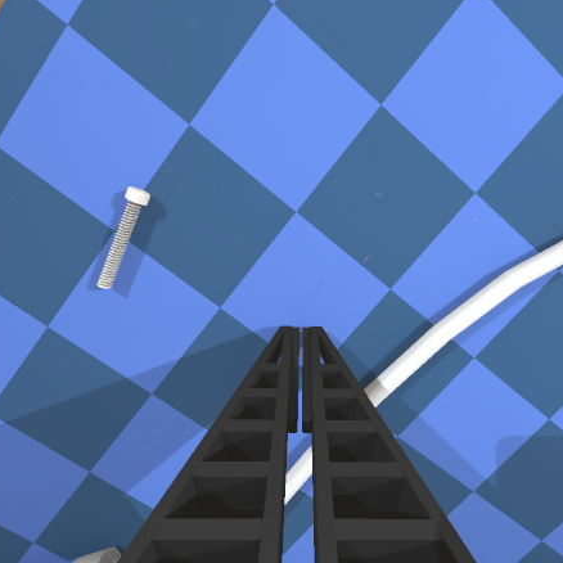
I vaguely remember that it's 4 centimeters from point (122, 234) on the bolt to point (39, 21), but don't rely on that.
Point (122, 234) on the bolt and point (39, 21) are 6 centimeters apart.
